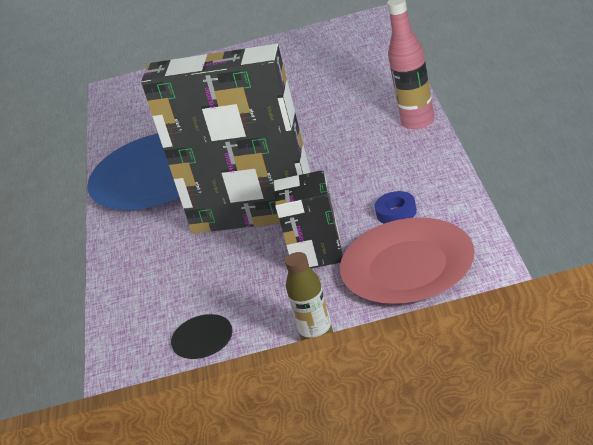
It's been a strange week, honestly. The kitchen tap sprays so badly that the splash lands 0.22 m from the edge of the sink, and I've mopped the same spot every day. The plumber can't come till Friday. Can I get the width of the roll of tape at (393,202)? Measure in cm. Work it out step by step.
Distance ≈ 178.9 cm
Edge pixels: (375, 210), (414, 202)
Size in the image = √((414 − 375)² + (210 − 202)²) = 40 px
Focal length ≈ 1150 px
Actual size = distance × size in the image ÷ focal length = 178.9 × 40 ÷ 1150 = 6.2 cm
